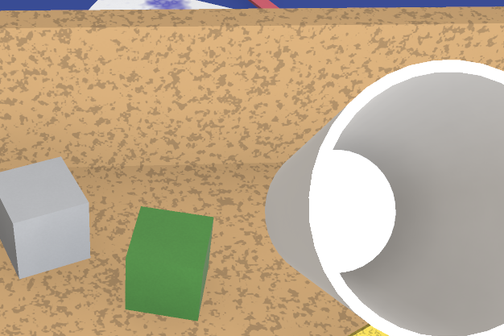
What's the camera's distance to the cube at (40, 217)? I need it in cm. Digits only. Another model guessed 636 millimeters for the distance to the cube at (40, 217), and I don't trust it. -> 32.6
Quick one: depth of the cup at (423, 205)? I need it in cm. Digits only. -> 29.4
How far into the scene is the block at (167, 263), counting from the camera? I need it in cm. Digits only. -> 31.3
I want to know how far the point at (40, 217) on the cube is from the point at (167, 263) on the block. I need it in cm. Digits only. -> 5.3
